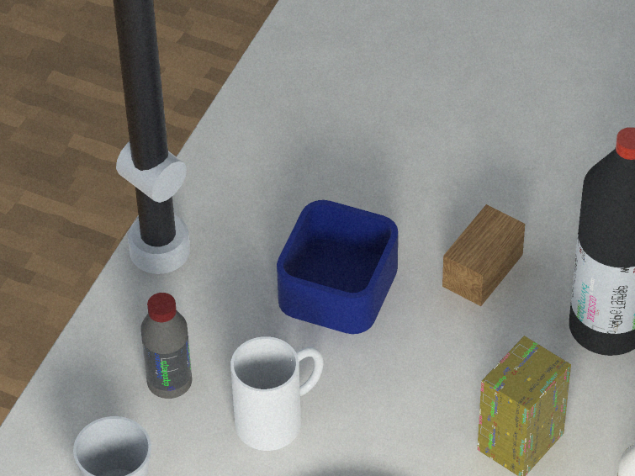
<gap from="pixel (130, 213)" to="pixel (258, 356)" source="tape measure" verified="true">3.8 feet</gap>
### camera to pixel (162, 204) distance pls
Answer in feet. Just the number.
9

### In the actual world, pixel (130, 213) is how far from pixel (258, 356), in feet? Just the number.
3.8

